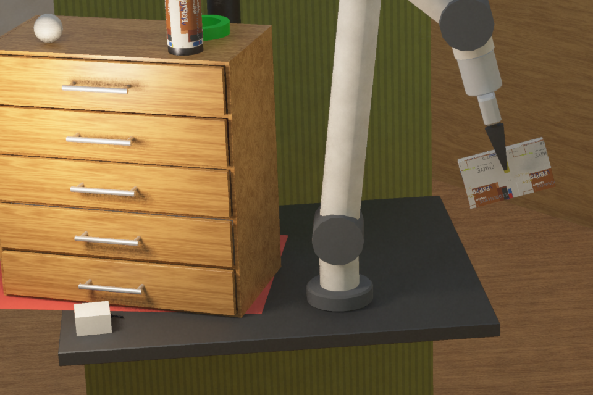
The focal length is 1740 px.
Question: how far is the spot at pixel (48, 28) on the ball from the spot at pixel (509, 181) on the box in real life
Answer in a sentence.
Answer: Measured point to point, the spot at pixel (509, 181) on the box and the spot at pixel (48, 28) on the ball are 3.1 ft apart.

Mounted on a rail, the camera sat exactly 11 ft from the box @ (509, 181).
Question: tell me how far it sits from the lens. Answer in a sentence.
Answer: Along the camera's viewing axis, the box @ (509, 181) is 11 ft out.

